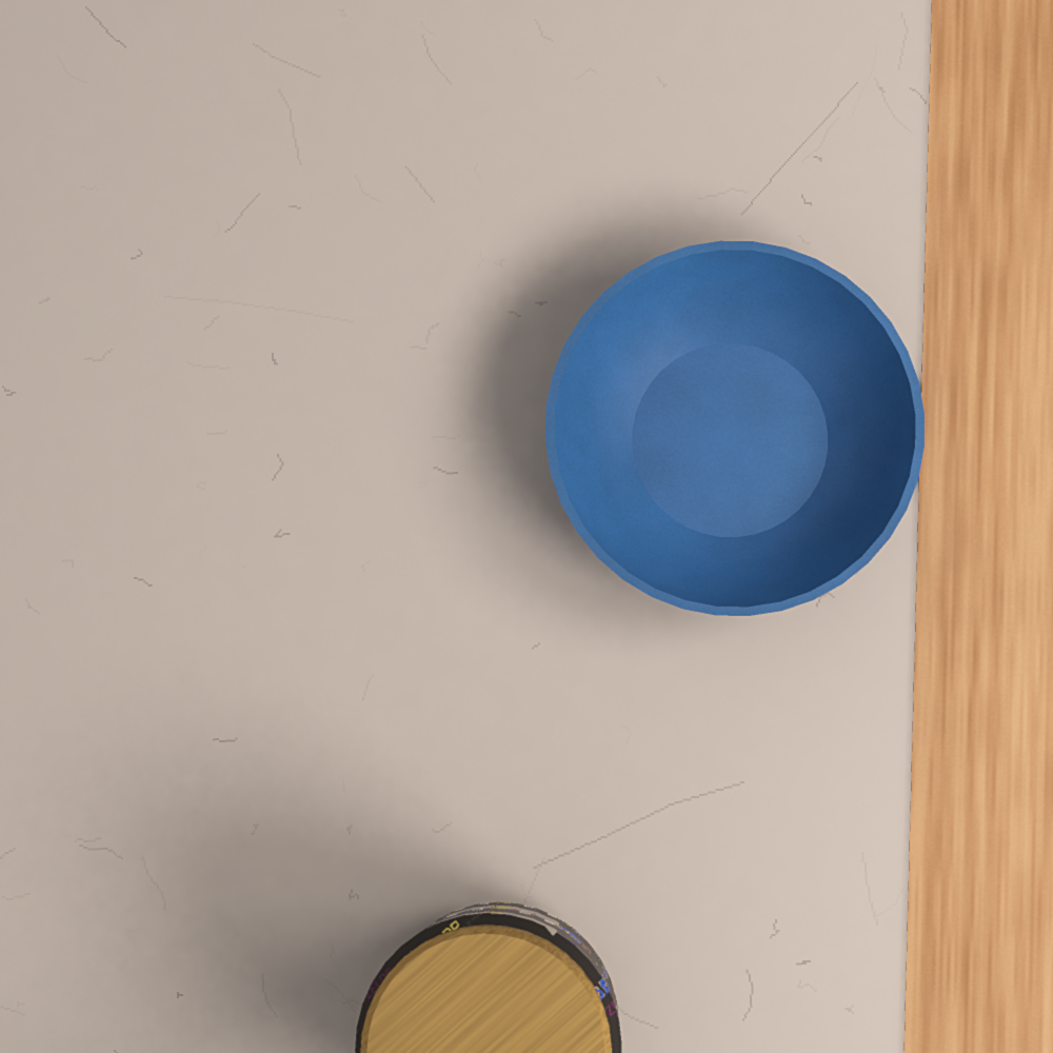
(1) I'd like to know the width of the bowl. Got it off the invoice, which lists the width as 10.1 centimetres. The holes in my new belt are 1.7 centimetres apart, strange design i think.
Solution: 10.1 centimetres
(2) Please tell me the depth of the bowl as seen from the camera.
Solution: 73.7 centimetres
